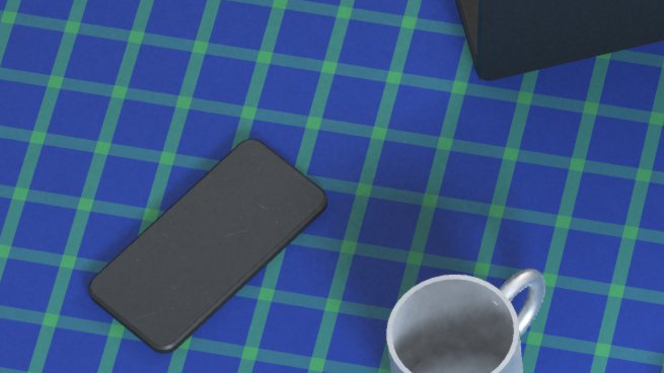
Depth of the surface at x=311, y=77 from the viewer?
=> ~10 ft
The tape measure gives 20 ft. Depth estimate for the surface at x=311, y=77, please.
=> 20 ft
